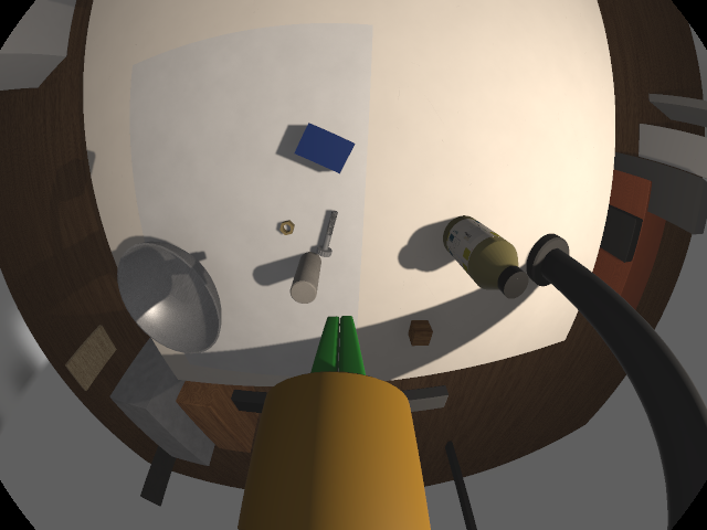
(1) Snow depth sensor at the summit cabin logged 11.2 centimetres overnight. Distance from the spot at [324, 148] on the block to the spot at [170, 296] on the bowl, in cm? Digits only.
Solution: 33.5
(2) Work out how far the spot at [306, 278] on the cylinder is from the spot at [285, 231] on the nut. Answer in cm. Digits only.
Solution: 8
